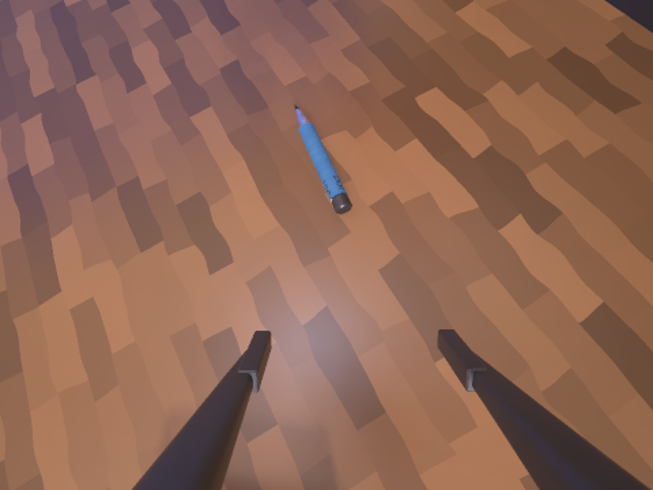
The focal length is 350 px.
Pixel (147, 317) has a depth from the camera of 0.227 metres.
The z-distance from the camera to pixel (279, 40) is 0.303 metres.
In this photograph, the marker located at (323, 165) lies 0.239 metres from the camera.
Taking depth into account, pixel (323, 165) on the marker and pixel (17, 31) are 0.378 metres apart.
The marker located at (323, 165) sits 0.239 metres from the camera.
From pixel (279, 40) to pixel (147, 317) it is 0.253 metres.
